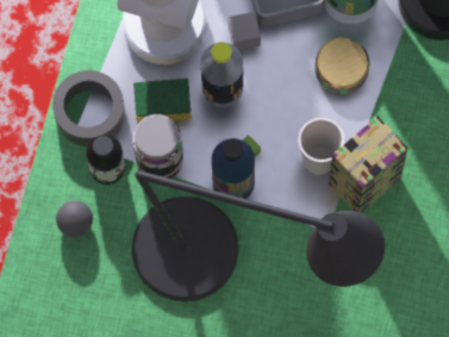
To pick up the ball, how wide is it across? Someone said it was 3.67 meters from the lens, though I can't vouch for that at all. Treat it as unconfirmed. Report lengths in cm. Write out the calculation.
Depth: about 345.0 cm
Edge pixels: (61, 231), (86, 206)
Apparent span = sqrt((86 - 61)^2 + (231 - 206)^2) = 35 px
Focal length: about 2270 px
Real span = depth * apparent span / focal length = 345.0 * 35 / 2270 = 5.3 cm
